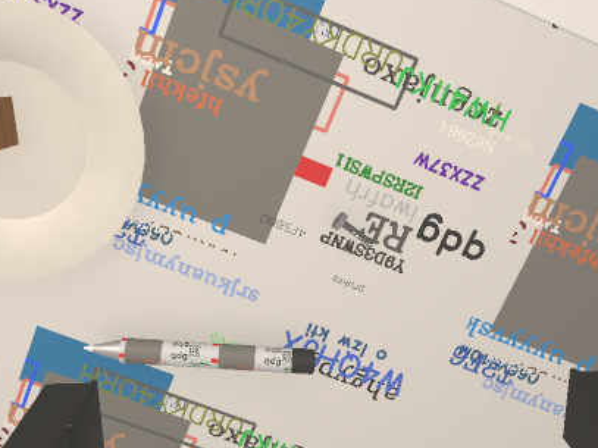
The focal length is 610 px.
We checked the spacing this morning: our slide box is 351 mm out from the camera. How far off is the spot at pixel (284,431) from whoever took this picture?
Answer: roughly 426 mm
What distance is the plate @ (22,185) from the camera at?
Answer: roughly 373 mm
